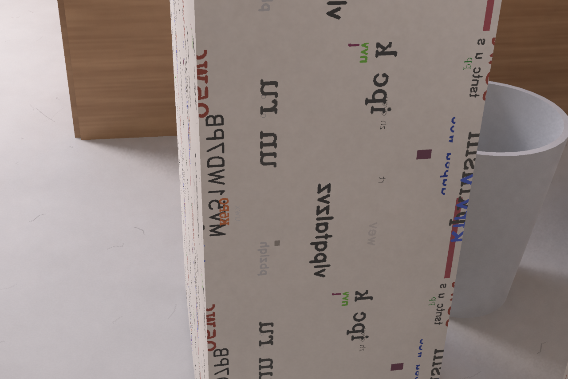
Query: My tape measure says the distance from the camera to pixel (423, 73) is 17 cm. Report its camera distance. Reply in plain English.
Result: The camera sees pixel (423, 73) at a depth of 17 cm.
